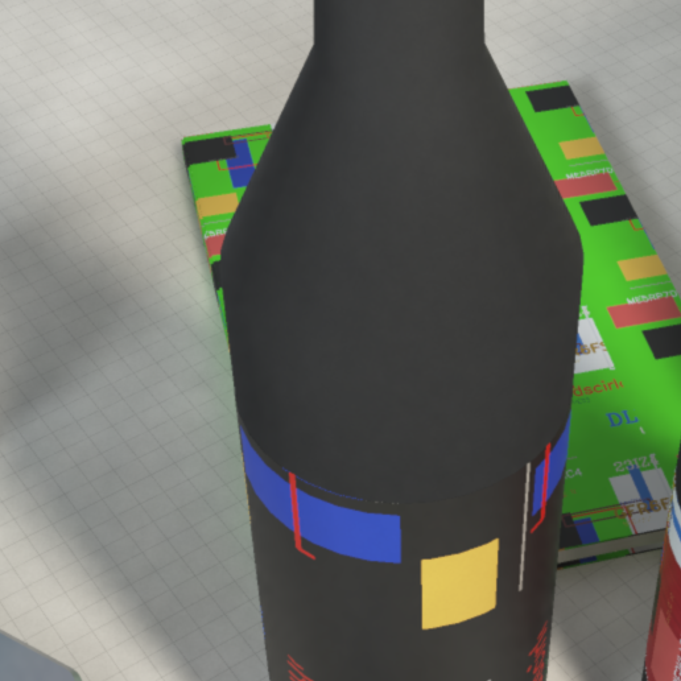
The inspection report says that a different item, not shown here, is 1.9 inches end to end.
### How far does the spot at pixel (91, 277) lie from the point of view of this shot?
24.5 inches

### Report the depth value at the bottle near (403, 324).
12.4 inches

